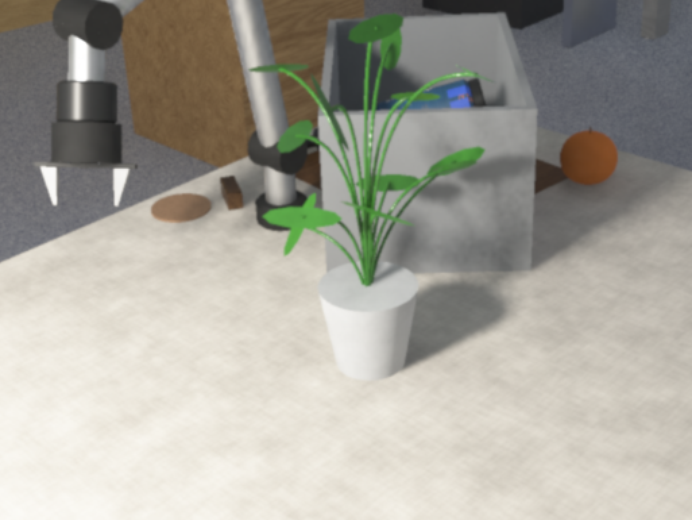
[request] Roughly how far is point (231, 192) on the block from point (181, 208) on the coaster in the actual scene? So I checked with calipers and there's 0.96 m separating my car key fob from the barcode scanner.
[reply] It comes to 0.08 m.
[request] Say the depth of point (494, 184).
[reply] Looks like 1.42 m.
